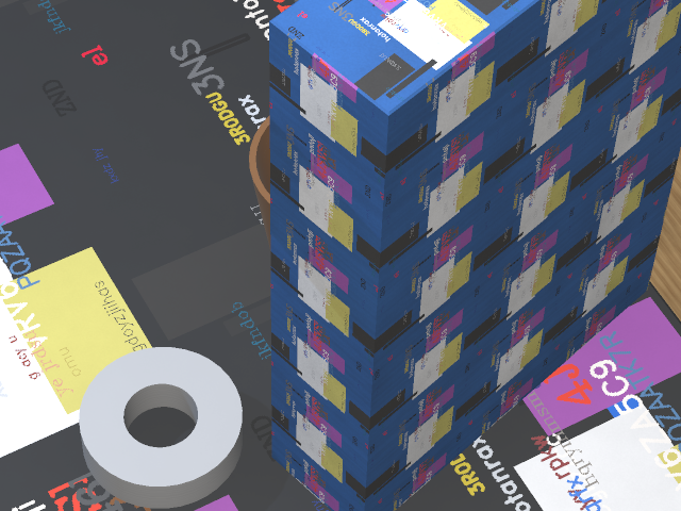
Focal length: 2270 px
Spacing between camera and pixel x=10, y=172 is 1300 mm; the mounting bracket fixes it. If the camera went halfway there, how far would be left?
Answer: That would be 650 mm.
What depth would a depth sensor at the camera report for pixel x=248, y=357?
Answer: 1231 mm from the camera.
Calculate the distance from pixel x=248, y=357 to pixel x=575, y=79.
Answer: 307 mm
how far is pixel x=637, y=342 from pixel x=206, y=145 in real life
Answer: 274 mm
